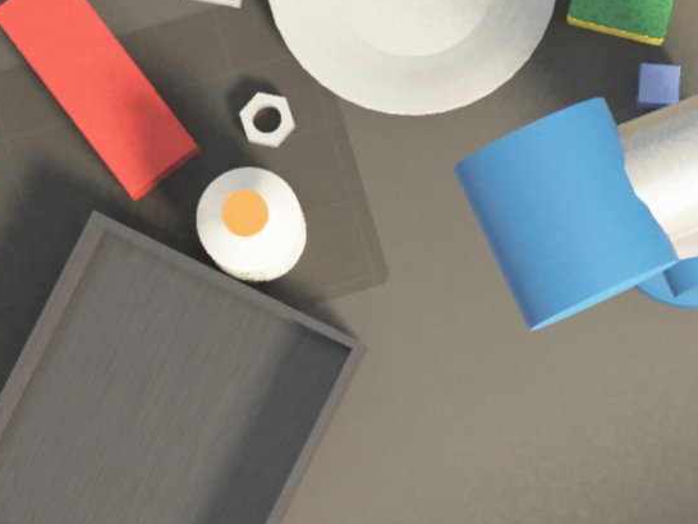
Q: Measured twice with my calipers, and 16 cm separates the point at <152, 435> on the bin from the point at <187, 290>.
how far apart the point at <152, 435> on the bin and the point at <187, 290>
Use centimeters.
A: 16 cm
